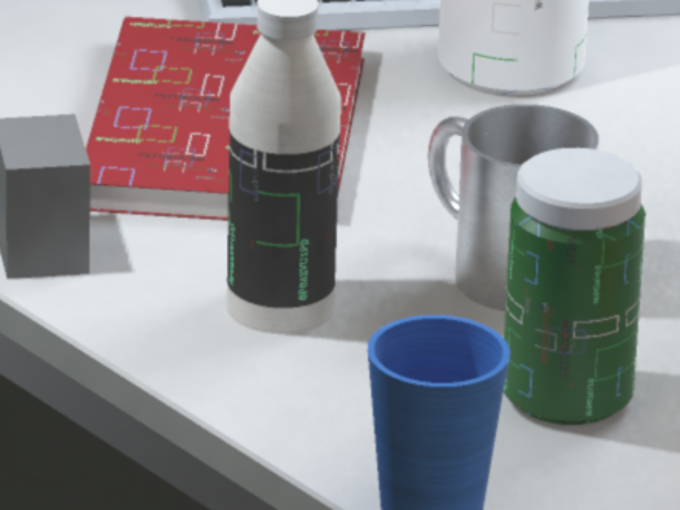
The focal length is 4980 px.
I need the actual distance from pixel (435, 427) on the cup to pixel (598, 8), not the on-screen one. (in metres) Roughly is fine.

around 0.6 metres

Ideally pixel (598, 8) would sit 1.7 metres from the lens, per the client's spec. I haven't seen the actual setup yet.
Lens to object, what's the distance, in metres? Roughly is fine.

around 2.8 metres

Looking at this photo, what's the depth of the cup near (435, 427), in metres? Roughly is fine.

around 2.3 metres

